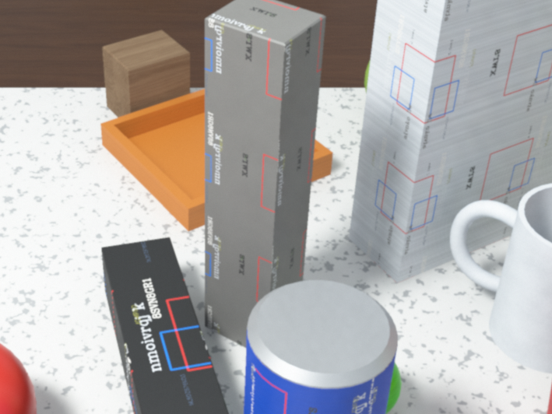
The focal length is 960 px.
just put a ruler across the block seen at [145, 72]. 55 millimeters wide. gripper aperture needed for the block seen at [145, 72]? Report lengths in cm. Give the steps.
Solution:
True size = 5.5 cm (as stated)
No estimate is needed, so the answer is 5.5 cm.
